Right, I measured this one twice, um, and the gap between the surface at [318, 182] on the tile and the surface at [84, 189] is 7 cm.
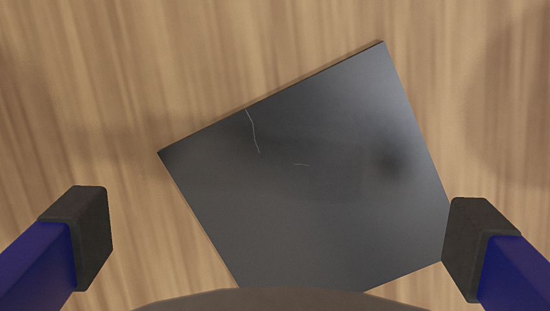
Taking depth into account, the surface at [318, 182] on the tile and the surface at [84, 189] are 7 cm apart.
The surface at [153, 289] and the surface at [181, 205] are 4 cm apart.
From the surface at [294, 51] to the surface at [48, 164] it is 9 cm.
